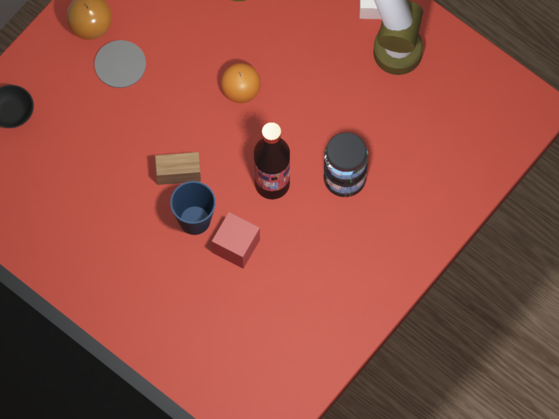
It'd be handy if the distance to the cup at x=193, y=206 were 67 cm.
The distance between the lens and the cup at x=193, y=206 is 445 cm.
